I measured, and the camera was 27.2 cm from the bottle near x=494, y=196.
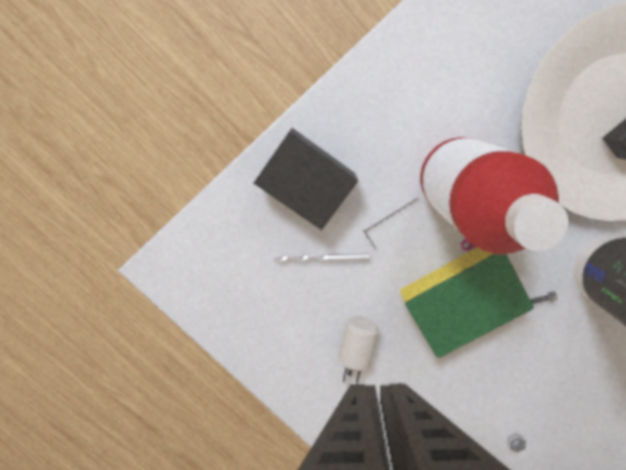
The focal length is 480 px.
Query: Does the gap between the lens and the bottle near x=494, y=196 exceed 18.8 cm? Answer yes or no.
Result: yes
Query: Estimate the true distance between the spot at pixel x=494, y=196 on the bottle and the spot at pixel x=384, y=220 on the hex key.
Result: 14.1 cm
